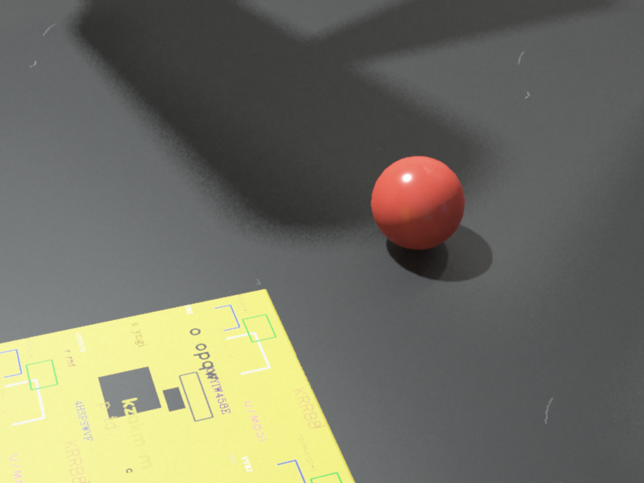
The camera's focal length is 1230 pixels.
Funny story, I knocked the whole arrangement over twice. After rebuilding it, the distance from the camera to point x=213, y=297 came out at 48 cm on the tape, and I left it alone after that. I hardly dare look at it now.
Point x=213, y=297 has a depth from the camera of 48 cm.
